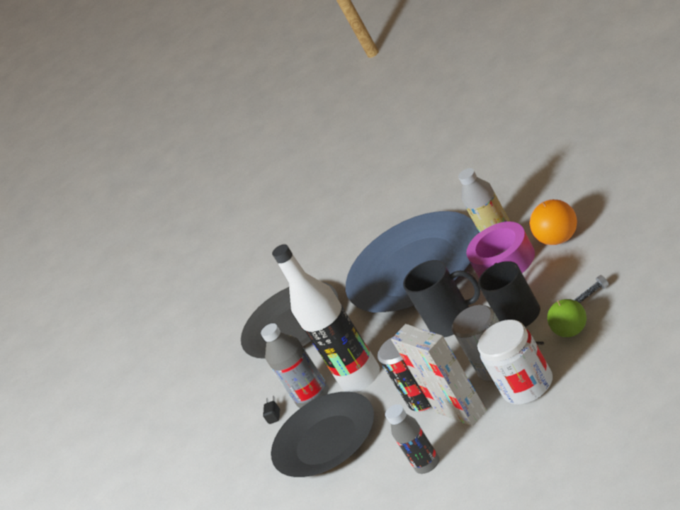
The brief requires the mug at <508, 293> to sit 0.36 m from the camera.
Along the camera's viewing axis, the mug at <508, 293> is 2.89 m out.
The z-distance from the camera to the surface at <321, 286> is 2.92 m.
